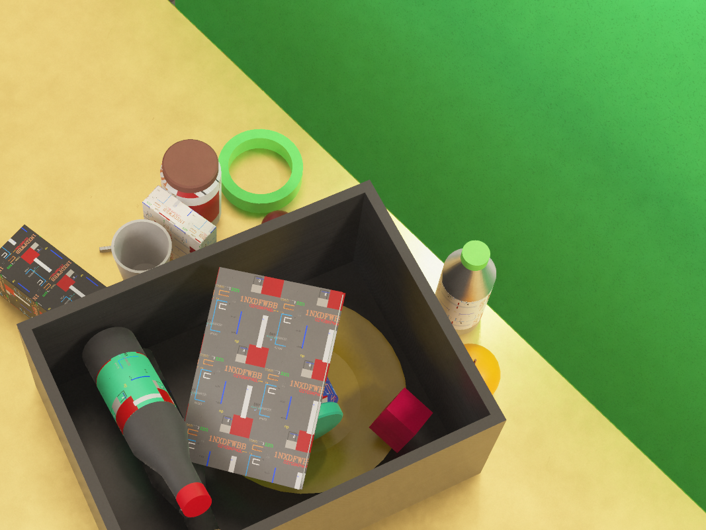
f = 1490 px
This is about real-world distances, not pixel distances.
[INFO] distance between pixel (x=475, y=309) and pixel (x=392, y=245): 14 cm
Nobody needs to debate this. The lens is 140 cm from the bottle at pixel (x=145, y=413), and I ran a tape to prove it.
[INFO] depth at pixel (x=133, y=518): 151 cm
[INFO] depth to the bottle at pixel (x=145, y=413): 140 cm
